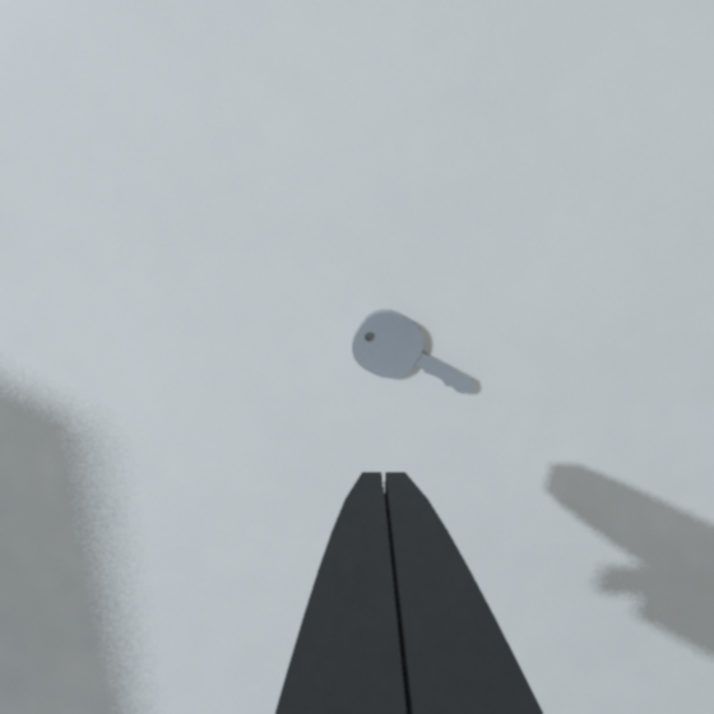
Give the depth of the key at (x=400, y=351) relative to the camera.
Approx. 185 millimeters

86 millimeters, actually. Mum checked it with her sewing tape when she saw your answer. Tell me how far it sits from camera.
86 millimeters

